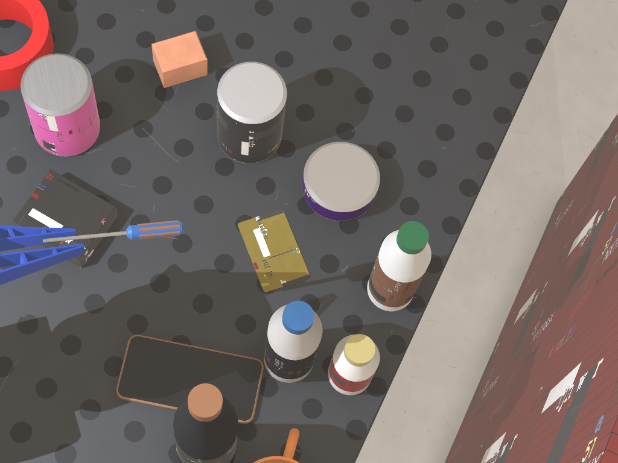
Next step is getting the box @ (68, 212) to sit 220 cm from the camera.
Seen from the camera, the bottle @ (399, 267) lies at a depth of 123 cm.
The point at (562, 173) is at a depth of 215 cm.
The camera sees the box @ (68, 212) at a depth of 133 cm.
